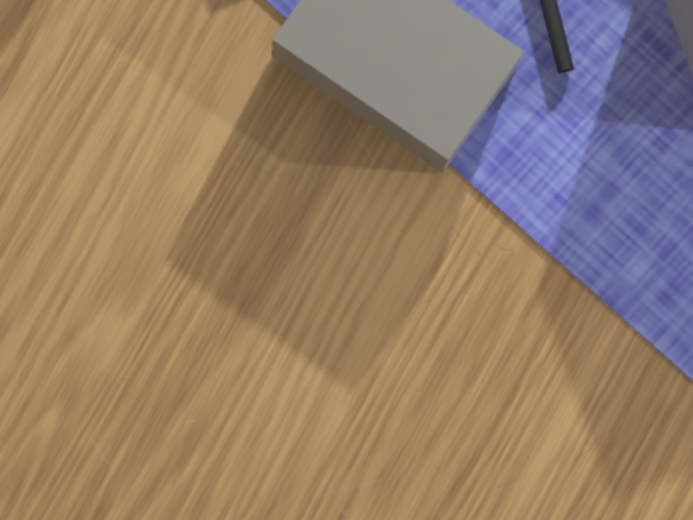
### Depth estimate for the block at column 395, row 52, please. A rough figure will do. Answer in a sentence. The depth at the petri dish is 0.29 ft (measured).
The depth of the block at column 395, row 52 is 4 ft.

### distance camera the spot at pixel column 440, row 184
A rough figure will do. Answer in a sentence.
The camera sees the spot at pixel column 440, row 184 at a depth of 4 ft.

